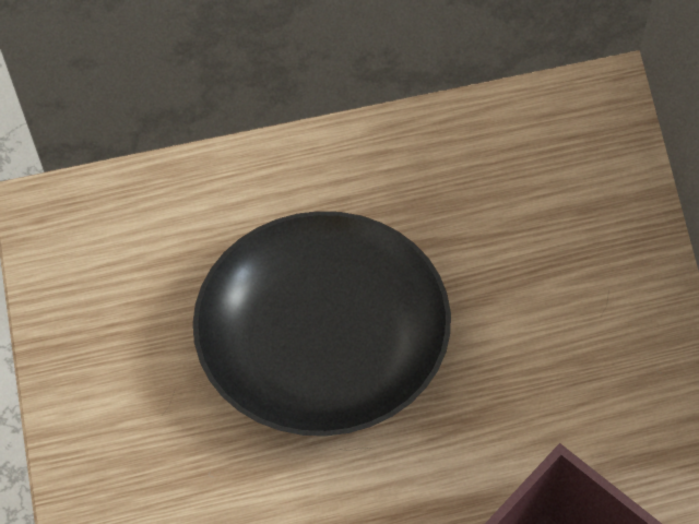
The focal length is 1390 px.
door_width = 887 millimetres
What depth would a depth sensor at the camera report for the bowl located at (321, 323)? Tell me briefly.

I'd say 793 millimetres.

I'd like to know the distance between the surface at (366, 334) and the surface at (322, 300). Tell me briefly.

The distance is about 34 millimetres.

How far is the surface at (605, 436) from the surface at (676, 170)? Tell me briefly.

Approximately 180 millimetres.

